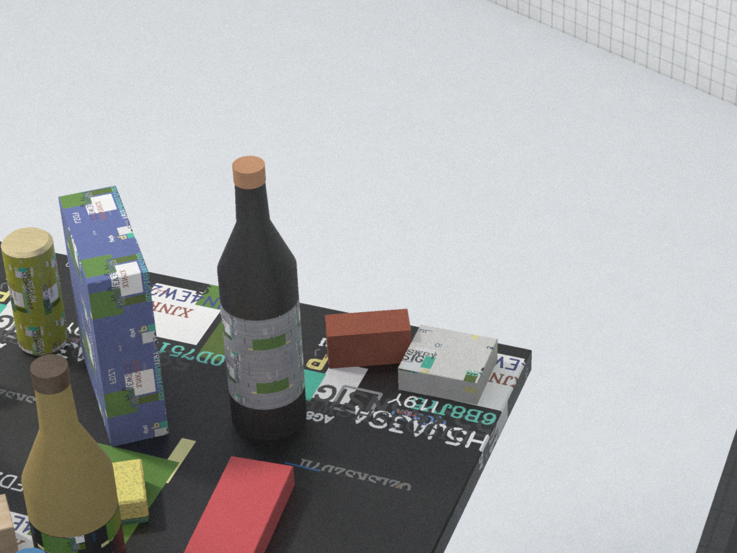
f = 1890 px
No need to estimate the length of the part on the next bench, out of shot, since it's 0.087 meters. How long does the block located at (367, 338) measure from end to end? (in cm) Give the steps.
Depth ≈ 194.4 cm
Opposite edges: (327, 341), (411, 335)
Apparent size = √((411 - 327)² + (341 - 335)²) = 84 px
Actual size = depth × apparent size / focal length = 194.4 × 84 / 1890 = 8.6 cm
